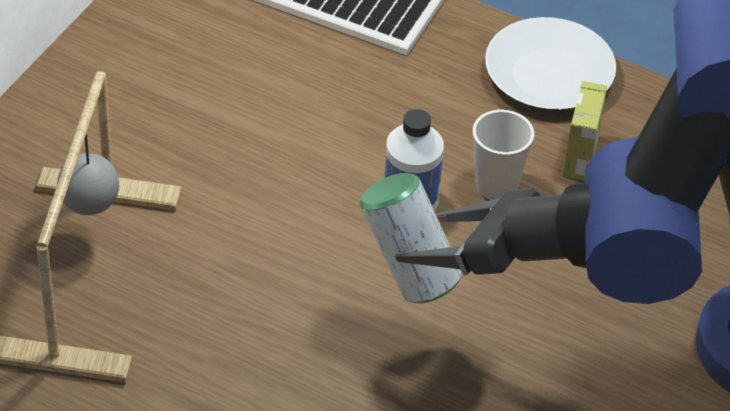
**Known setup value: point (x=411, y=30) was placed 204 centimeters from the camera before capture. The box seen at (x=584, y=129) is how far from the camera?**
189 centimeters

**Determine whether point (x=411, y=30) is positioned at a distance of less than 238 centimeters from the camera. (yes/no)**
yes

